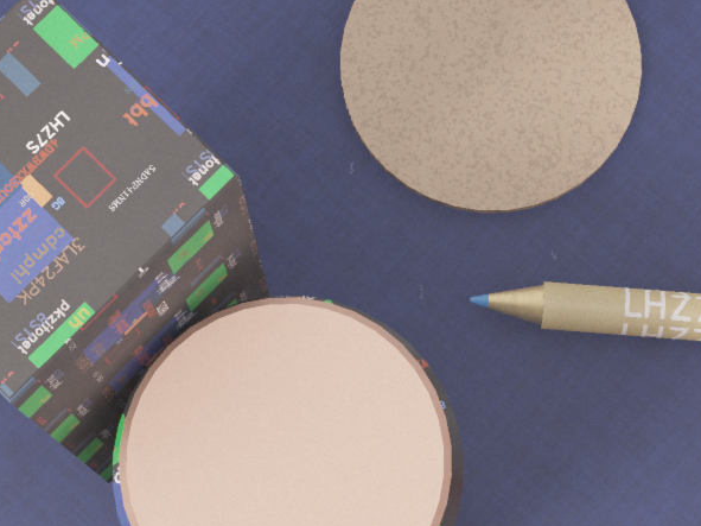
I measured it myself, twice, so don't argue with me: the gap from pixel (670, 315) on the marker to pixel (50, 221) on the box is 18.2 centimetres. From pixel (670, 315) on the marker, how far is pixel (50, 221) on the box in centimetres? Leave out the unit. 18.2
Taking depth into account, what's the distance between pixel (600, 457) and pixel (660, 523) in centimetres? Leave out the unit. 2
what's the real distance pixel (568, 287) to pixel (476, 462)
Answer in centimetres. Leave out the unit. 4.5
